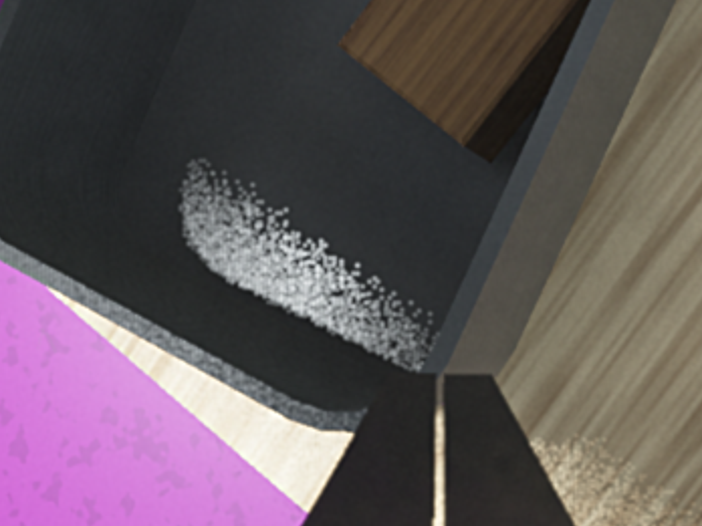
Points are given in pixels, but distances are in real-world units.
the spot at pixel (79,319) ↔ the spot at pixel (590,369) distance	4.8 inches.
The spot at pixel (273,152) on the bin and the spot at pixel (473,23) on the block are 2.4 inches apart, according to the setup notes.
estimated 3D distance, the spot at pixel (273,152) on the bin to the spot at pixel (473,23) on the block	2.4 inches.
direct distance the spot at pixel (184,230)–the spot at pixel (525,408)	3.4 inches.
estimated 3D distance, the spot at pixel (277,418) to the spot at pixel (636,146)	3.9 inches.
